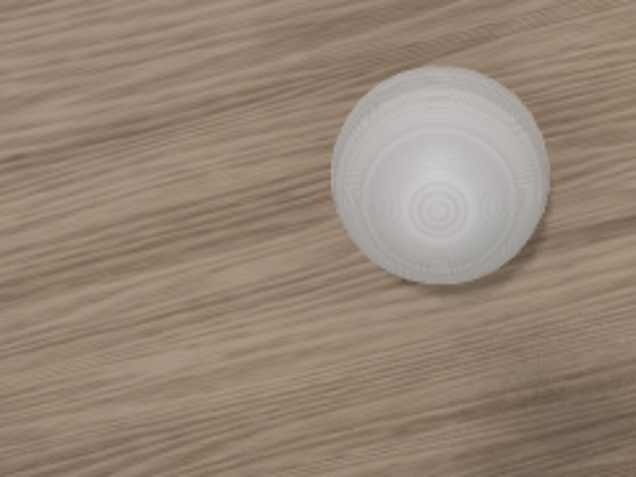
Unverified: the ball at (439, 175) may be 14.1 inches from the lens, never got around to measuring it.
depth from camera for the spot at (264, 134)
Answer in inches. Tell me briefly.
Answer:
Depth: 13.5 inches.
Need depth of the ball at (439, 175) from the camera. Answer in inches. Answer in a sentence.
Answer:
It's roughly 10.7 inches from the lens.
